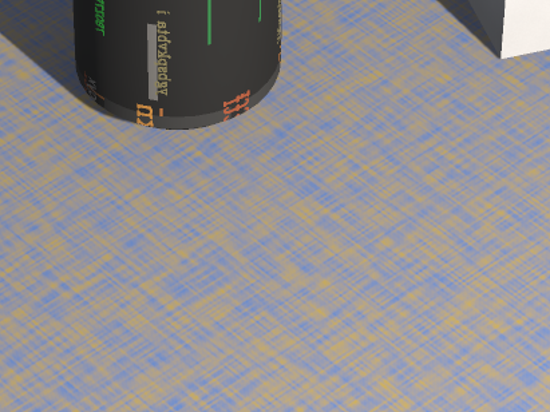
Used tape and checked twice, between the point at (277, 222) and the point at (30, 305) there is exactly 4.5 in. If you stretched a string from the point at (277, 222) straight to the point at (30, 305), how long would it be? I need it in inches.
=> 4.5
